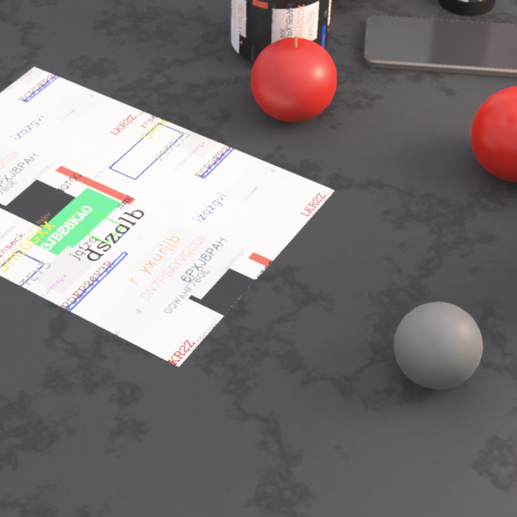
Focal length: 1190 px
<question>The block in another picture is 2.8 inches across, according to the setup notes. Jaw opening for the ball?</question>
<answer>approx. 2.1 inches</answer>
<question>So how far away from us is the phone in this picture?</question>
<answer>approx. 40.6 inches</answer>
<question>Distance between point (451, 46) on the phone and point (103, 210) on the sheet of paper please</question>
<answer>approx. 13.8 inches</answer>
